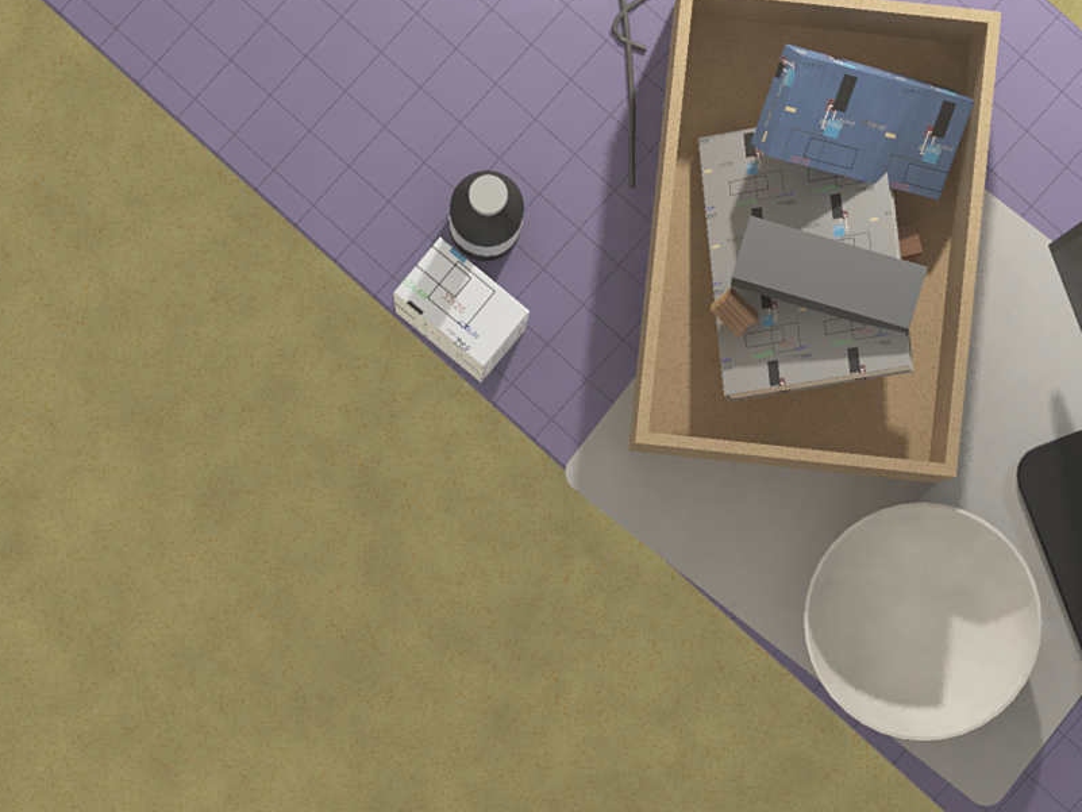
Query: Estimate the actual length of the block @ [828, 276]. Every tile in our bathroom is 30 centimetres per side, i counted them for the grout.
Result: approximately 15 centimetres
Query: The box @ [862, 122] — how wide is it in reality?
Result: approximately 9 centimetres
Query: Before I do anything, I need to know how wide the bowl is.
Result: approximately 19 centimetres
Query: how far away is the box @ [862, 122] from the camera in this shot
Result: approximately 336 centimetres
